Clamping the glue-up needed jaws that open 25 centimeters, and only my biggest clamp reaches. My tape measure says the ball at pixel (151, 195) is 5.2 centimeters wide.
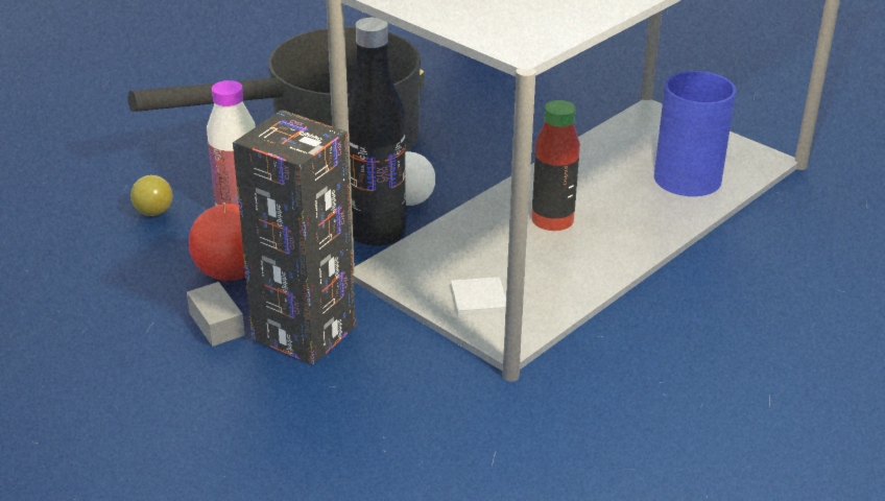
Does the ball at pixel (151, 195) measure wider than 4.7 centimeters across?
yes
